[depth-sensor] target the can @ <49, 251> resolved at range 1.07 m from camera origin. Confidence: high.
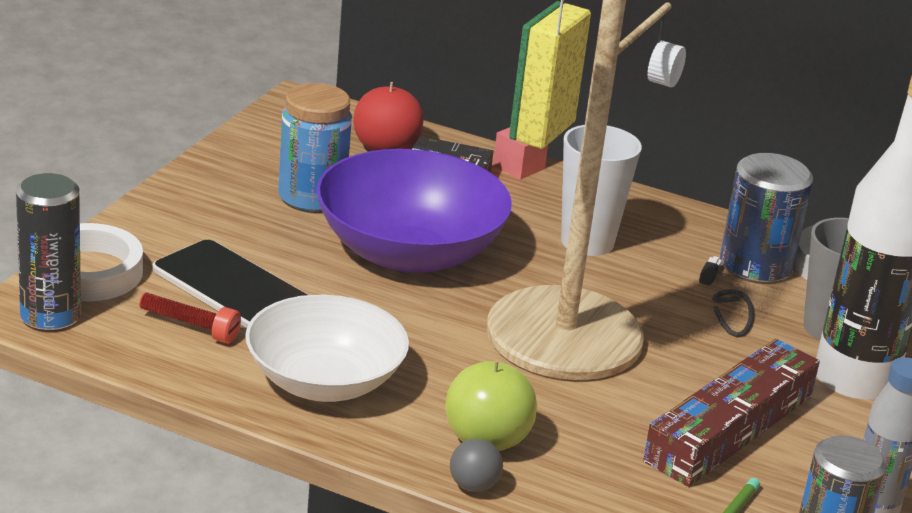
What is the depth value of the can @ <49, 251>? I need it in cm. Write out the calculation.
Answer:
Distance from the camera = 107.0 cm (your figure)
No estimate is needed, so the answer is 107.0 cm.
